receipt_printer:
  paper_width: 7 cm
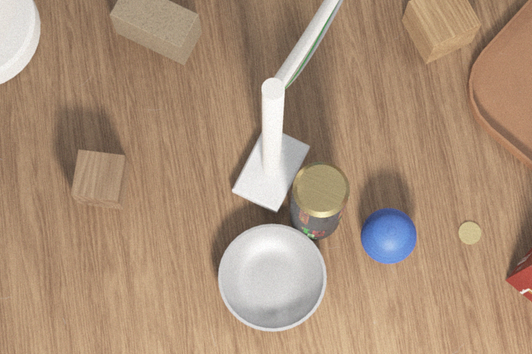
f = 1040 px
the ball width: 6 cm.
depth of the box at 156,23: 107 cm.
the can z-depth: 95 cm.
